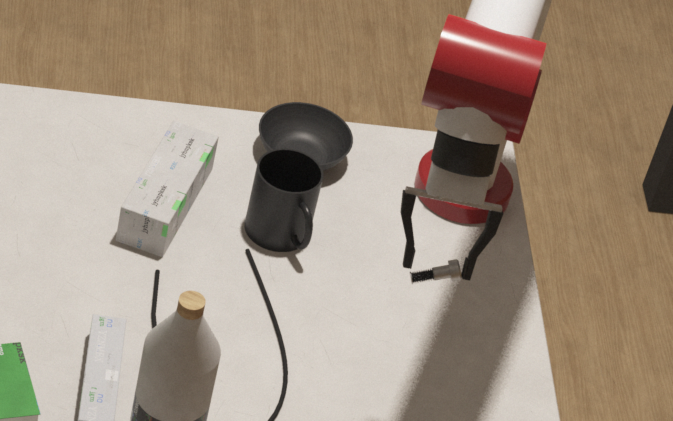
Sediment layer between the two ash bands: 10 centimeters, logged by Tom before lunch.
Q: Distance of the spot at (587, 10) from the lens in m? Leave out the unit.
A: 4.77
